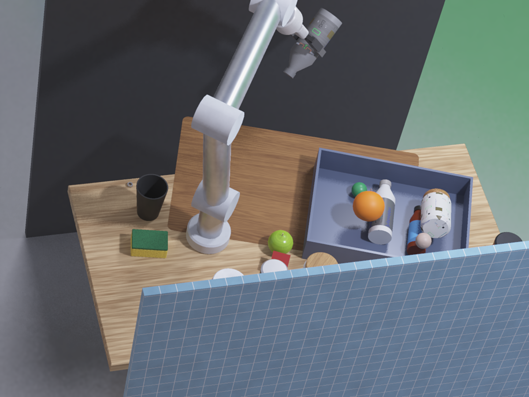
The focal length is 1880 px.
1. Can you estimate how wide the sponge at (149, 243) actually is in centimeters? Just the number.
9
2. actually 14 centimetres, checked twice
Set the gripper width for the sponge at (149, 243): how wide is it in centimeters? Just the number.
14
